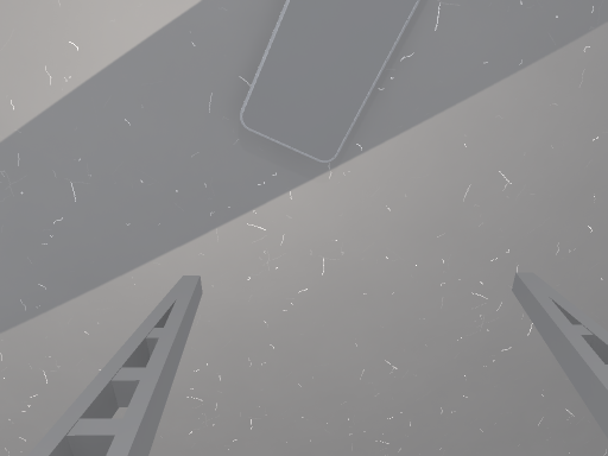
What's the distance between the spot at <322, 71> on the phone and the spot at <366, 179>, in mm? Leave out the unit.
87
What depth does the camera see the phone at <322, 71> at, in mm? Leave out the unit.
304
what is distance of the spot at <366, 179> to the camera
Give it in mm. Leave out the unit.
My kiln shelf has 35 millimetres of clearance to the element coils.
350
